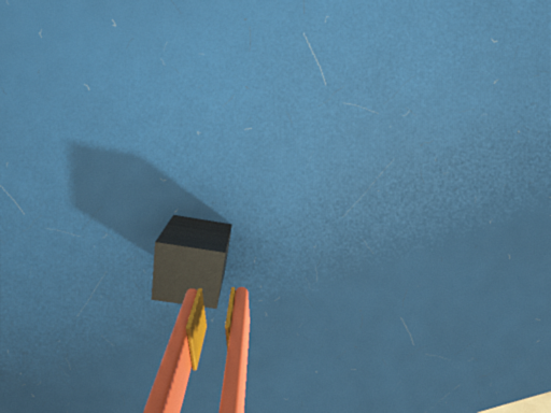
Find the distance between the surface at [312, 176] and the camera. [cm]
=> Approx. 22.7 cm
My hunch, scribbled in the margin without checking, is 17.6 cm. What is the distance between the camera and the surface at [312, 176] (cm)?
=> Approx. 22.7 cm
